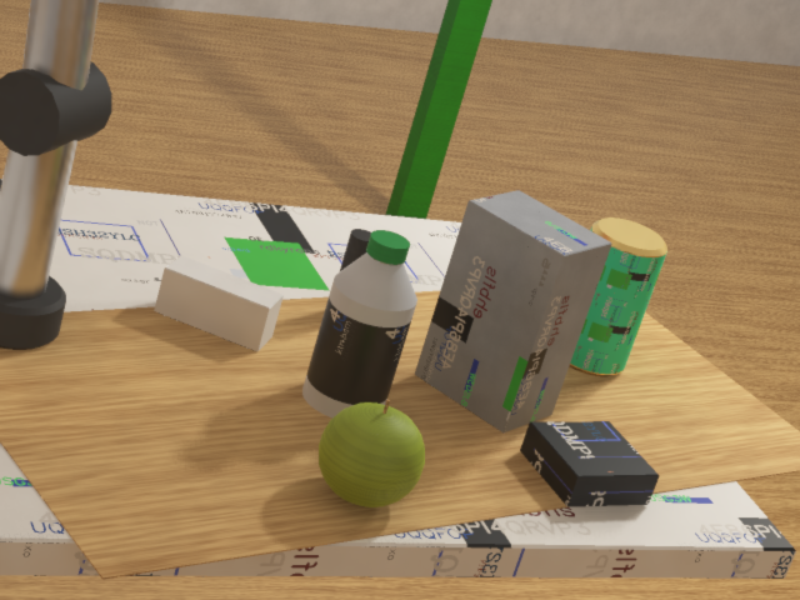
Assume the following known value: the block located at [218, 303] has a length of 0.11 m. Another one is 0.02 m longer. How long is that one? It works out to 0.13 m.
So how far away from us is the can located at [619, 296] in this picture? It's 1.83 m away.
